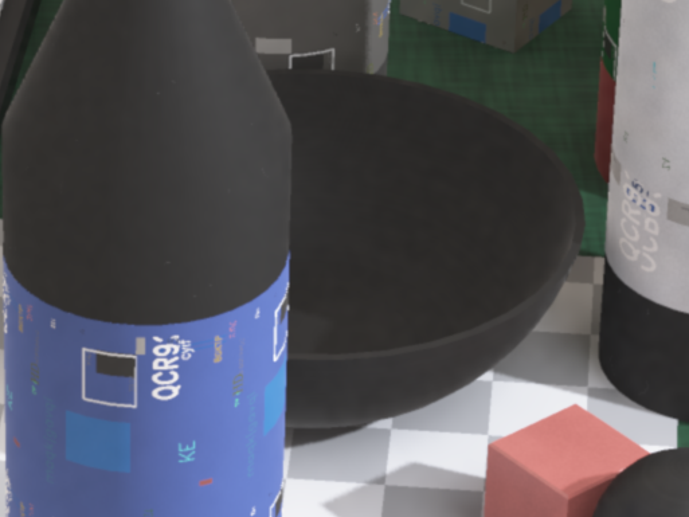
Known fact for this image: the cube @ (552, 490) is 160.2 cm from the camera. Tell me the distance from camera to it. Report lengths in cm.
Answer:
I'll go with the given 160.2 cm.
